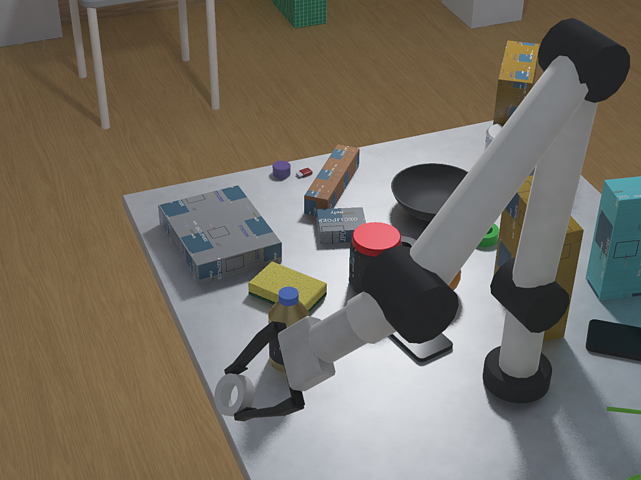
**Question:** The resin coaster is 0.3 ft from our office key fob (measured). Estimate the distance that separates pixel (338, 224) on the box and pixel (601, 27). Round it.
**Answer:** 9 ft

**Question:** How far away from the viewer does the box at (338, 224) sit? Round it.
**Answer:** 6 ft

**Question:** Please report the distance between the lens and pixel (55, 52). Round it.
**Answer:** 14 ft

